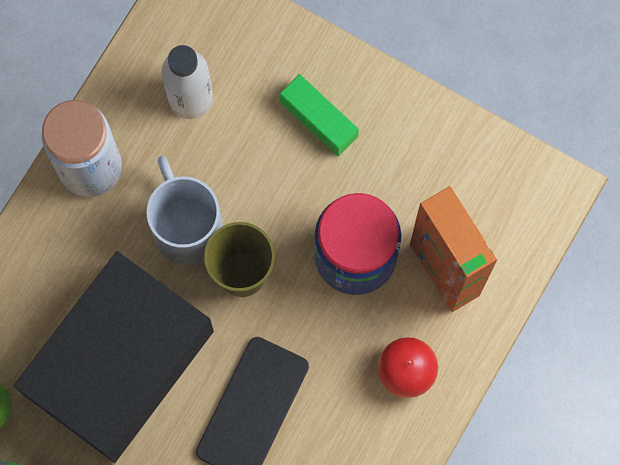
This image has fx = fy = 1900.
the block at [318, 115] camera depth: 2.05 m
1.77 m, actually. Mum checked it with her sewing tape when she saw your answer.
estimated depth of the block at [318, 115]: 1.77 m
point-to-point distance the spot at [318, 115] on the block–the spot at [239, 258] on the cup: 0.15 m
